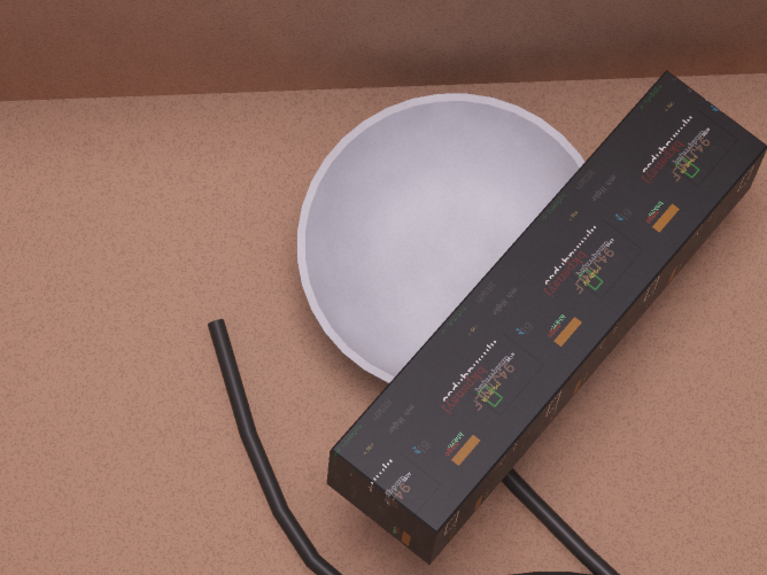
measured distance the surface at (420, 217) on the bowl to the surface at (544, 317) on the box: 10.9 cm
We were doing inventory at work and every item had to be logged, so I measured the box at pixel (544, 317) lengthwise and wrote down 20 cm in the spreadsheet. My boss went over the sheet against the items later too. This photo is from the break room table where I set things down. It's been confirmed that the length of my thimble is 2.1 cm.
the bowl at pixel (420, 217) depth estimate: 101 cm
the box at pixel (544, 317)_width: 5.2 cm
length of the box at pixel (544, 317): 20 cm
